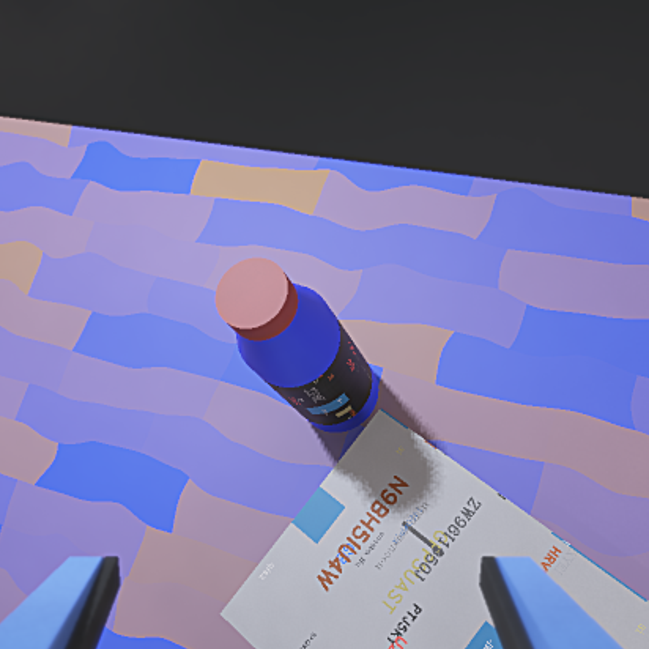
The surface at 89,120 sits 148.1 cm from the camera.
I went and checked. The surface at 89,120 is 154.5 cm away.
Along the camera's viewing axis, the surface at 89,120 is 154.5 cm out.
